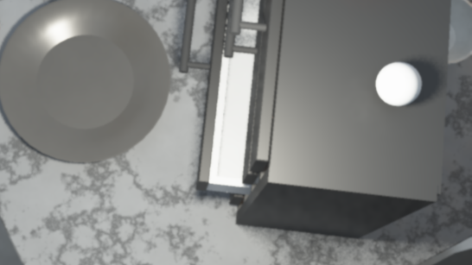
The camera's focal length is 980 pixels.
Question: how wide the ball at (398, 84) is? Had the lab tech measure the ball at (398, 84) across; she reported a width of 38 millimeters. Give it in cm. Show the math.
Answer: True size = 3.8 cm, as given
No estimate is needed, so the answer is 3.8 cm.
